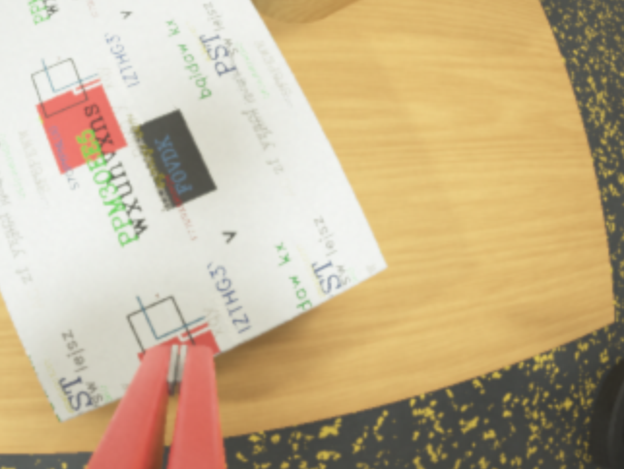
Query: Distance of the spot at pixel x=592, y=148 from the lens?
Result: approximately 31 cm
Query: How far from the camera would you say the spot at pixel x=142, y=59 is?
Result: approximately 15.9 cm
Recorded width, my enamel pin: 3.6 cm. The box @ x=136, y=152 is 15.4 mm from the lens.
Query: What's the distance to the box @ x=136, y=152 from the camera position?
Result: That 15.4 mm doesn't fit this picture. I'd estimate 15.4 cm.
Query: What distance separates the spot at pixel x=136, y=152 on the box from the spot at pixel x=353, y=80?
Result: approximately 13.6 cm
